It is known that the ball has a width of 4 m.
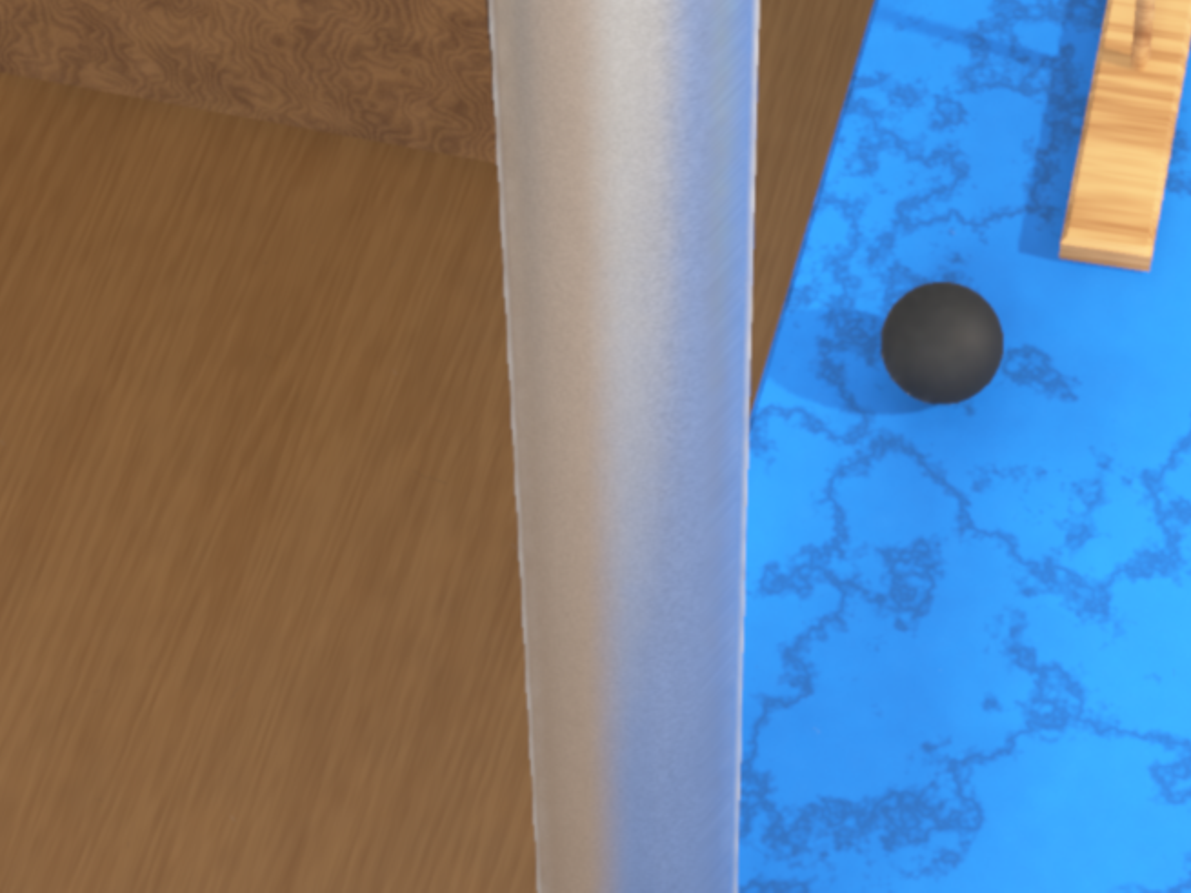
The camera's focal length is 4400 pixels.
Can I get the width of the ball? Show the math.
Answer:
4 m can't be right, so I'll go by the picture.
Distance ≈ 140.6 cm
Edge pixels: (880, 343), (1002, 343)
Size in pixels = 1002 − 880 = 122 px
Physical size = distance × size in pixels ÷ focal length = 140.6 × 122 ÷ 4400 = 3.9 cm
